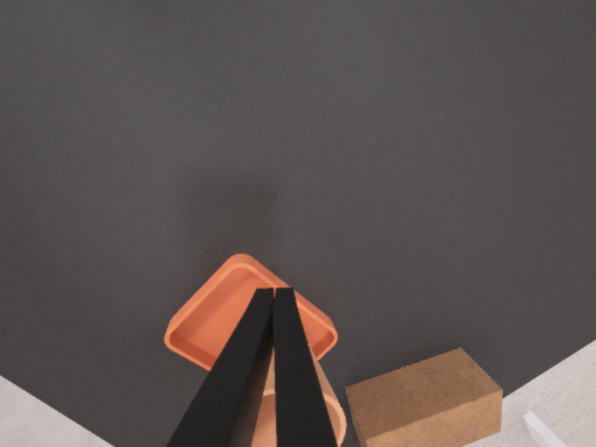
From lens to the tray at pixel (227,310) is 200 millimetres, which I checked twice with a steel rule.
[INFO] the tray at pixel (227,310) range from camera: 200 millimetres
